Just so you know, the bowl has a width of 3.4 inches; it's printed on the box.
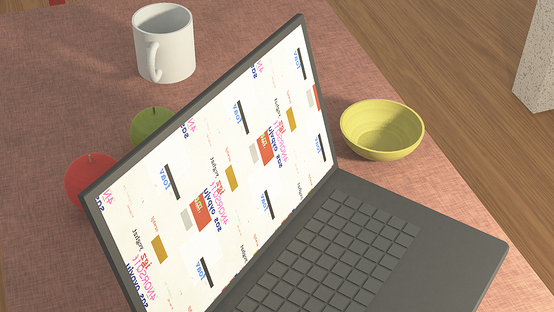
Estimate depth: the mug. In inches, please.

32.8

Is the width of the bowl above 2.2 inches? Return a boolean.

true

